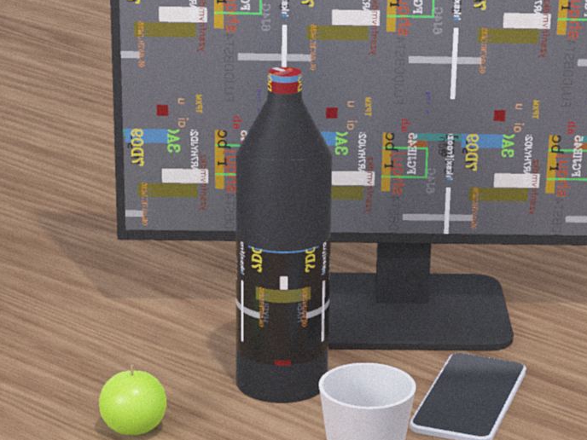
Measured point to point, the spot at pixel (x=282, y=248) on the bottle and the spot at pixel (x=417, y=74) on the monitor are 0.25 m apart.
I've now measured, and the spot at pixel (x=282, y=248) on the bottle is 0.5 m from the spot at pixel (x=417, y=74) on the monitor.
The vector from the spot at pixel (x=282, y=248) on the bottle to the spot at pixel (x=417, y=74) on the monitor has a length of 0.5 m.
